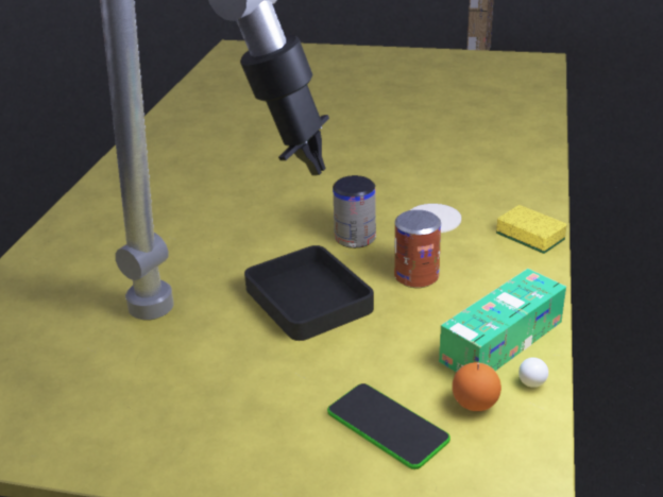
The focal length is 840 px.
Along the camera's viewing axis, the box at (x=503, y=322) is 118.2 cm out.
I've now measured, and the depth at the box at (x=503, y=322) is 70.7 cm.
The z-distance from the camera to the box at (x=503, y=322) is 70.7 cm.
